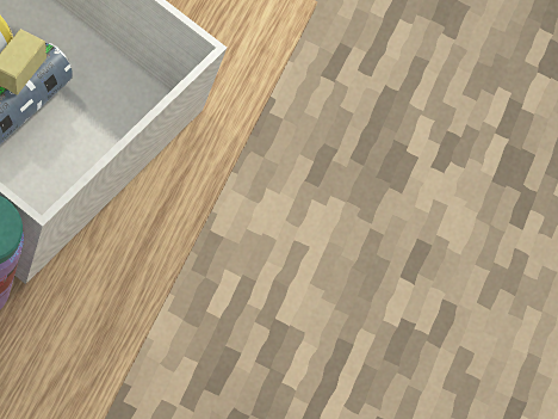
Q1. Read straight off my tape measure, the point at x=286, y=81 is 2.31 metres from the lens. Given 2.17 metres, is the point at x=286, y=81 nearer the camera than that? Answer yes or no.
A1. no

